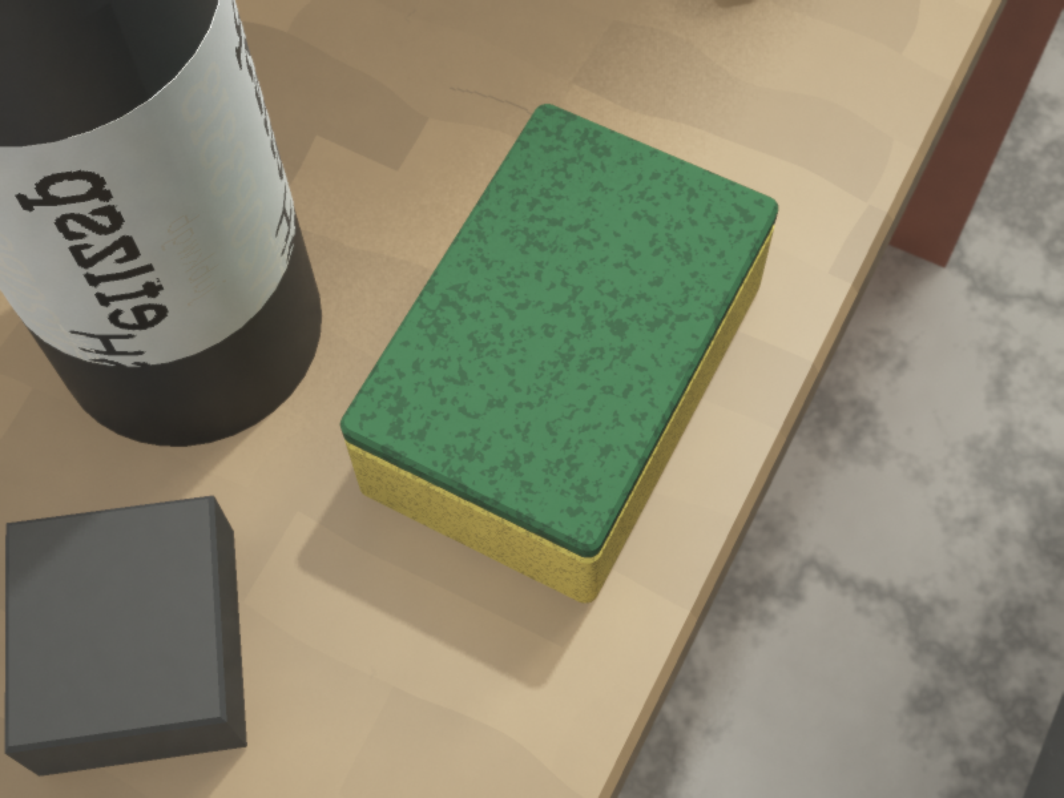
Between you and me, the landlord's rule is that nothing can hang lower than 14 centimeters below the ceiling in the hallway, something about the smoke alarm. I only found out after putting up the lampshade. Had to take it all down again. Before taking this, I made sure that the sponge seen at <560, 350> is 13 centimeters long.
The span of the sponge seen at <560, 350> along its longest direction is 13 centimeters.
